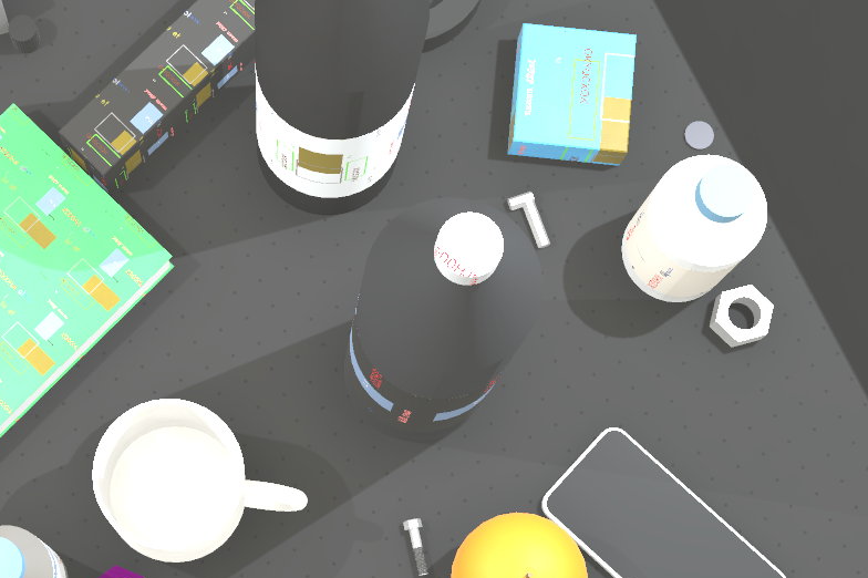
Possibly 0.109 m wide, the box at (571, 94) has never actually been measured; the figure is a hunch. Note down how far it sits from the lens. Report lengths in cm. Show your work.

Physical size ≈ 7.1 cm
Edges: (514, 89), (630, 99)
Apparent size = √((630 − 514)² + (99 − 89)²) = 116 px
Focal length ≈ 1890 px
Distance from the camera = focal length × physical size ÷ apparent size = 1890 × 7.1 ÷ 116 = 115.7 cm
